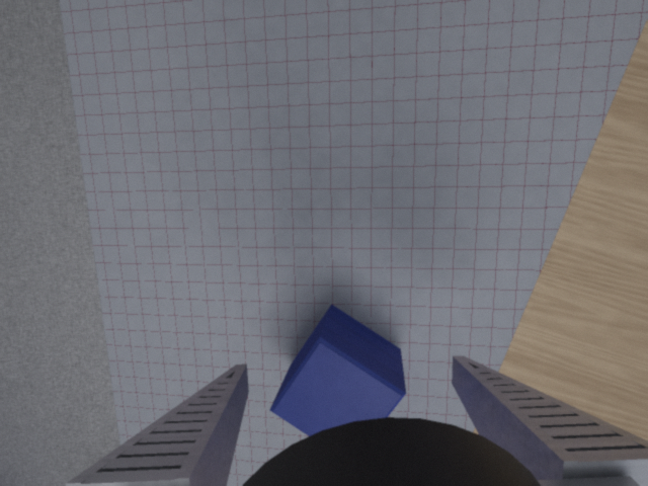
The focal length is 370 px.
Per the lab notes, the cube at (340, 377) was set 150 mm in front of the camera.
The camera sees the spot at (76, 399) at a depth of 1292 mm.
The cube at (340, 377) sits 150 mm from the camera.
